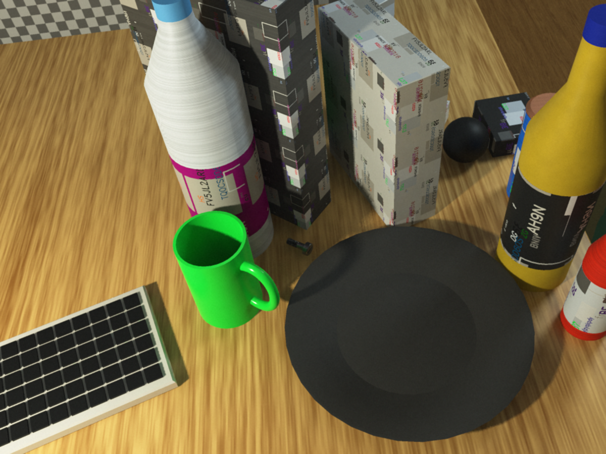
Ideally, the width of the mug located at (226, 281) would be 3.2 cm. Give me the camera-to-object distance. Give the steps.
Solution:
Real span ≈ 6.9 cm
Endpoints: (188, 284), (251, 254)
Span in the image = √((251 - 188)² + (284 - 254)²) = 70 px
Focal length ≈ 610 px
Distance from the camera = focal length · real span / span in the image = 610 · 6.9 / 70 = 60.1 cm
